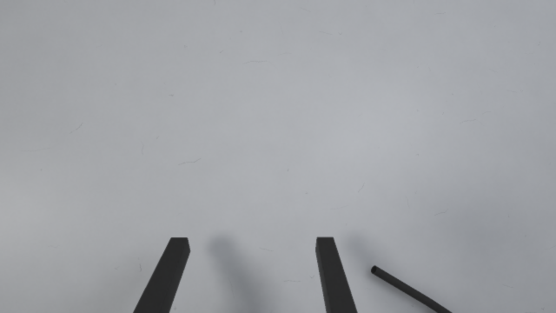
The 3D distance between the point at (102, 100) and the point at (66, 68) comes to 0.029 metres.
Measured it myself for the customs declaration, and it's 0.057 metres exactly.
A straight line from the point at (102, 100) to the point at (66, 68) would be 0.057 metres long.
